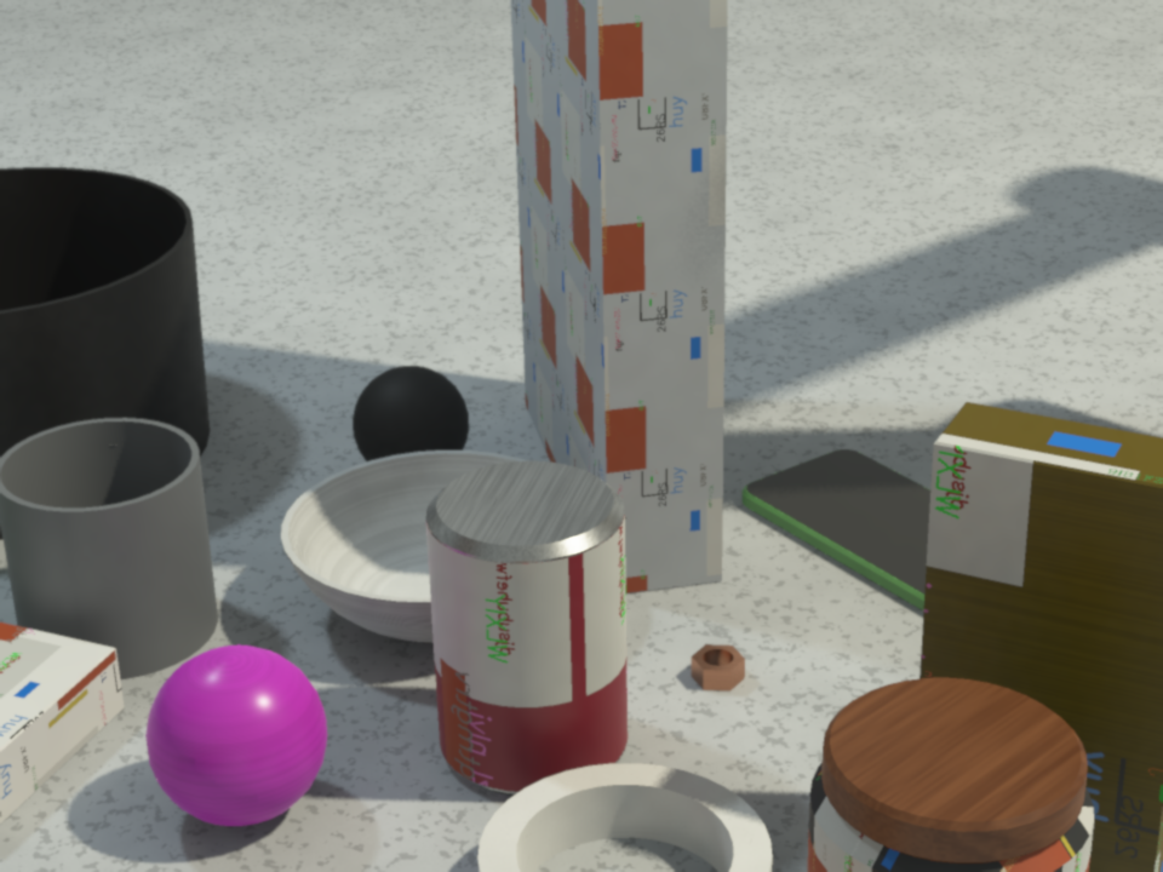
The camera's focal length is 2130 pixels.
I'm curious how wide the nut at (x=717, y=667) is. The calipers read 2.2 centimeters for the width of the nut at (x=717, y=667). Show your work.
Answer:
Actual size ≈ 2.2 cm (from the question)
No estimate is needed, so the answer is 2.2 cm.
